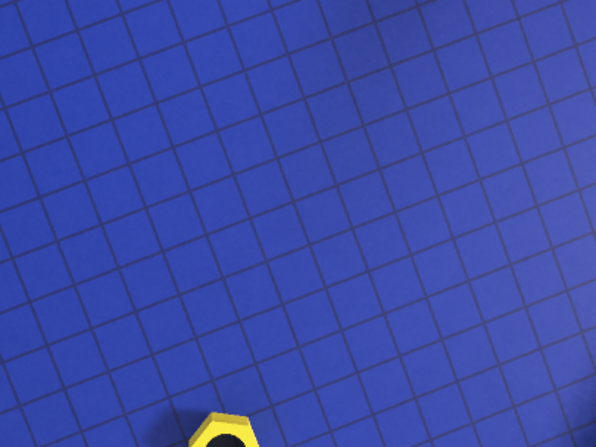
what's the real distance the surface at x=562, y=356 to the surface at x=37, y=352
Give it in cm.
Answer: 10.9
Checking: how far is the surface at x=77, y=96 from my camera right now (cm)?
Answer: 17.4
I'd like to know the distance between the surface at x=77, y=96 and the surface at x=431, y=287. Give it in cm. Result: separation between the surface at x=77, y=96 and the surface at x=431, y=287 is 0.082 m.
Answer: 8.2
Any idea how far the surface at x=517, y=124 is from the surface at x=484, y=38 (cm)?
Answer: 1.9
